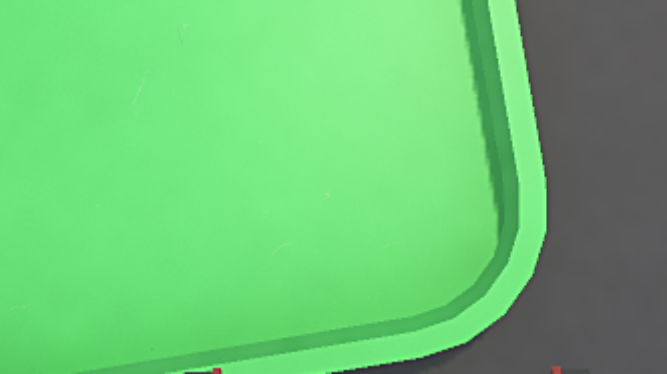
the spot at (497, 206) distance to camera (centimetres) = 19
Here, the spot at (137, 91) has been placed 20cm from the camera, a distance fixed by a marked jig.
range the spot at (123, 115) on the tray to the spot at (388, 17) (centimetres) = 9
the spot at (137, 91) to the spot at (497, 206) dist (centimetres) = 12
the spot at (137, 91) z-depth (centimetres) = 20
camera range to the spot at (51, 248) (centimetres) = 20
